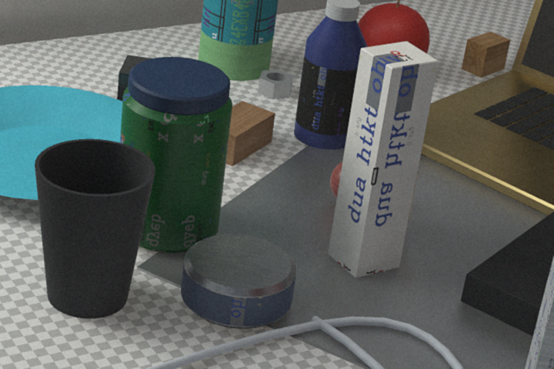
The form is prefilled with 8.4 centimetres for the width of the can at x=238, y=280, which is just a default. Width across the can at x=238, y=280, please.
8.2 centimetres
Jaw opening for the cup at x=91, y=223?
7.3 centimetres
